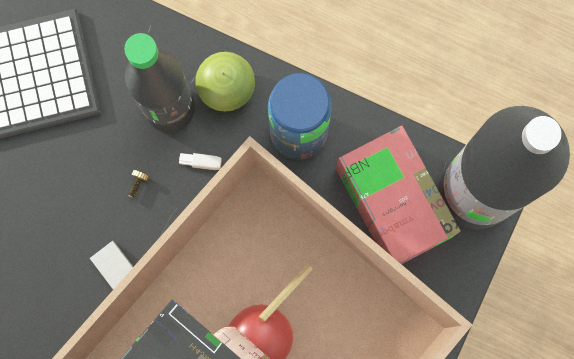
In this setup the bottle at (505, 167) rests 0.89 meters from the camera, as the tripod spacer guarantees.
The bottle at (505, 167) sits 0.89 meters from the camera.
